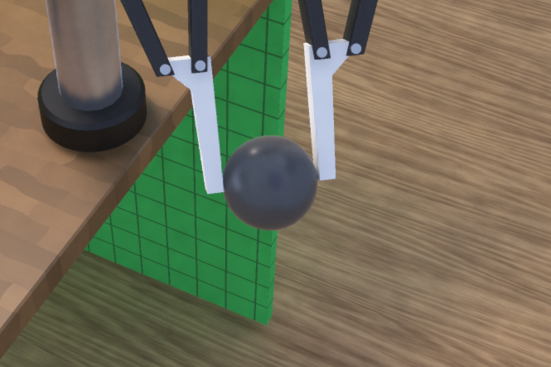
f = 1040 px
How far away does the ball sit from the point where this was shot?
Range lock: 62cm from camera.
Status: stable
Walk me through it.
Depth = 62.0 cm (from the question)
So the depth is 62.0 cm.
